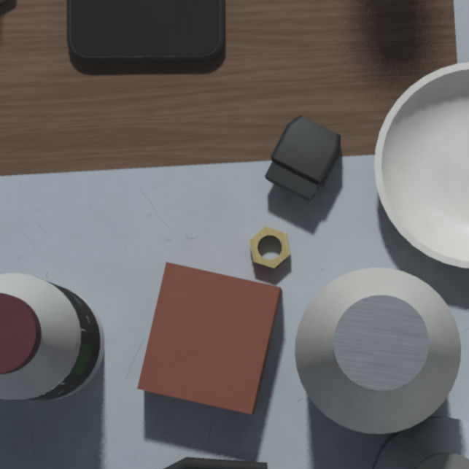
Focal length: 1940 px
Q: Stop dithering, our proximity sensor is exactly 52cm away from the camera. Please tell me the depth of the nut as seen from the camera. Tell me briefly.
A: 83cm from the camera.
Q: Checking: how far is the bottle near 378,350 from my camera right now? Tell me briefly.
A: Looks like 60cm.
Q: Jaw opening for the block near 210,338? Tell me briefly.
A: 5cm, roughly.
